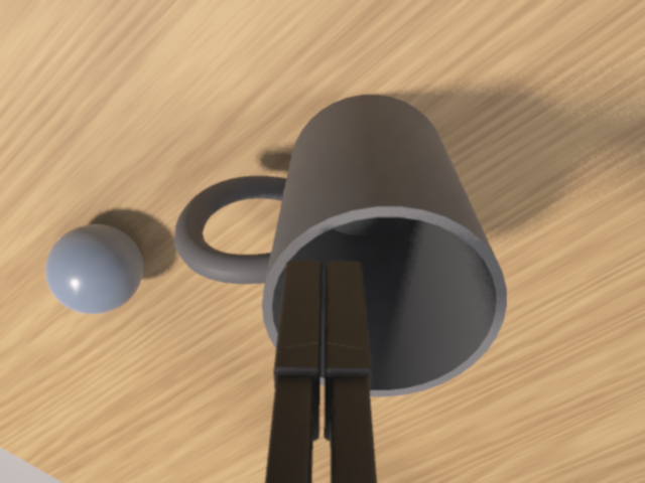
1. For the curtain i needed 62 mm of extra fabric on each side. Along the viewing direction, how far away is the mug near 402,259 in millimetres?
228
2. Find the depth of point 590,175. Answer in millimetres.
236
